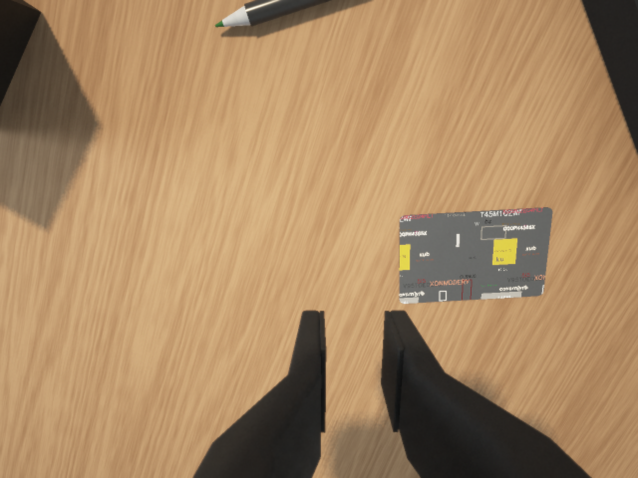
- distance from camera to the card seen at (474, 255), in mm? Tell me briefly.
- Depth: 235 mm.
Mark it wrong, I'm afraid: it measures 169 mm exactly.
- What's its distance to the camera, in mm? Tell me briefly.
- 169 mm from the camera.
